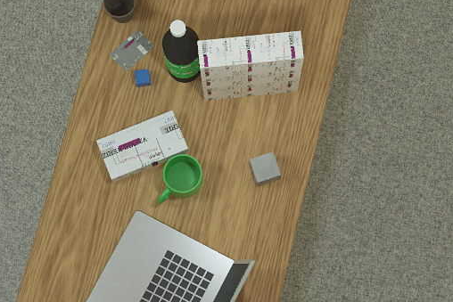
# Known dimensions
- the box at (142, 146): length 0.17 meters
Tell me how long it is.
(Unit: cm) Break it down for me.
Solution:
Physical size = 17.0 cm, as given
Answer: 17.0 cm
